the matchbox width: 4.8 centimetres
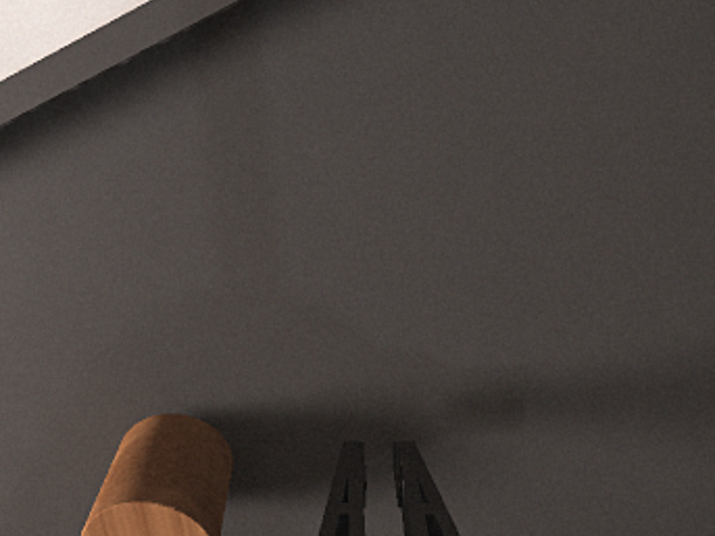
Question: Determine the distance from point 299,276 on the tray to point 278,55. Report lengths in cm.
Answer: 5.3 centimetres

